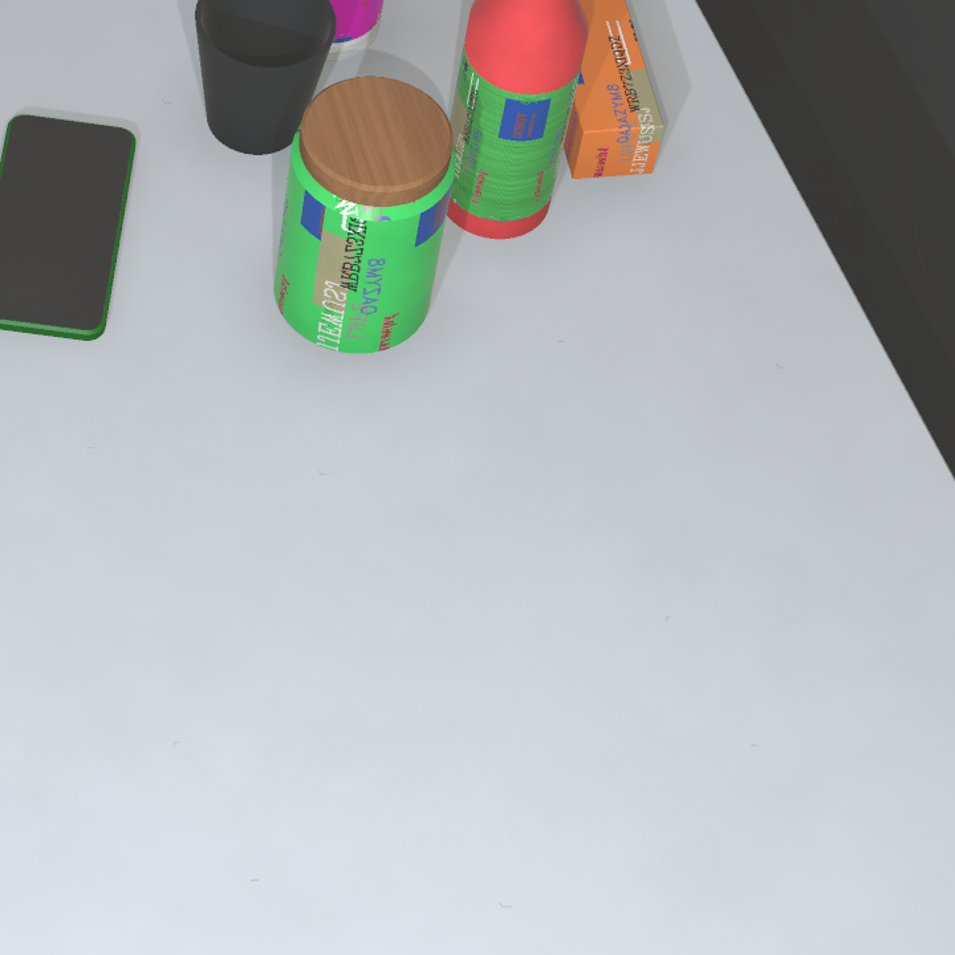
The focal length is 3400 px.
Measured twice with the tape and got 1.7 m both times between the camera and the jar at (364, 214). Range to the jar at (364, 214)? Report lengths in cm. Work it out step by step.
Depth = 170.0 cm, as given
So the depth is 170.0 cm.
